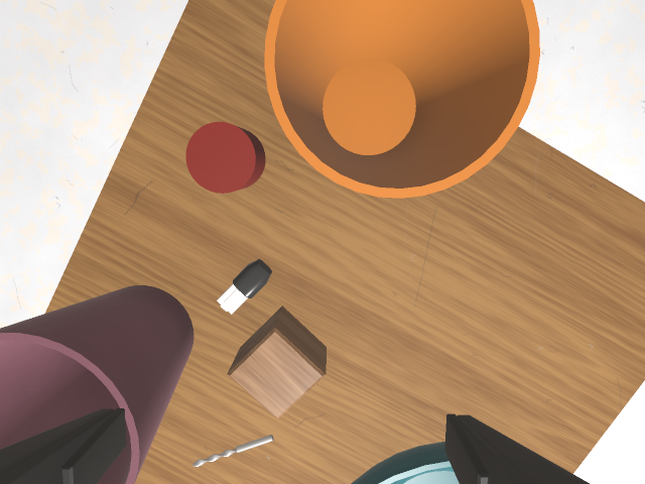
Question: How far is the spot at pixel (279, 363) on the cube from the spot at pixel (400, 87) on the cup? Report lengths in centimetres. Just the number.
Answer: 16

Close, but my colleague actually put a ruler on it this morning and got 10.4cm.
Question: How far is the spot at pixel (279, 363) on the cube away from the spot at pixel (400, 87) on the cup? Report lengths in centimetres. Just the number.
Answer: 10.4

